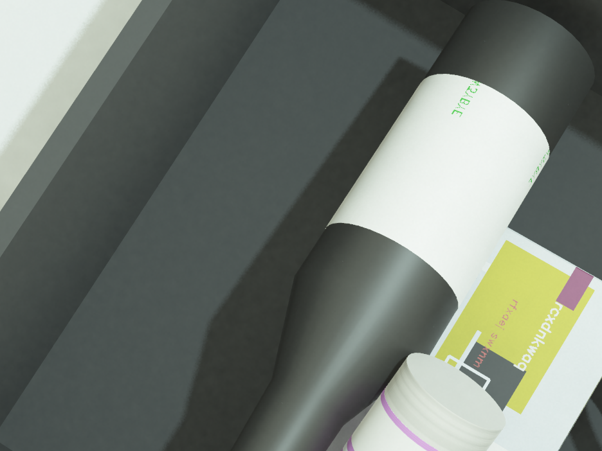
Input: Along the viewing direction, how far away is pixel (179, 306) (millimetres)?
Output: 658 millimeters
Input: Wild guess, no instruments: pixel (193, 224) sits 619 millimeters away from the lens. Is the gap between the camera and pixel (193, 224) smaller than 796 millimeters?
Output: yes
